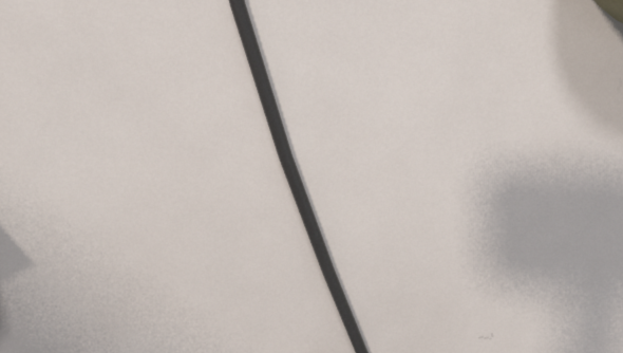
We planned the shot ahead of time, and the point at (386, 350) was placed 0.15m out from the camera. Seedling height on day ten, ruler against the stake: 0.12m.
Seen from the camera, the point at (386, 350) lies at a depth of 0.15m.
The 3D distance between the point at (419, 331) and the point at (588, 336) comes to 0.045m.
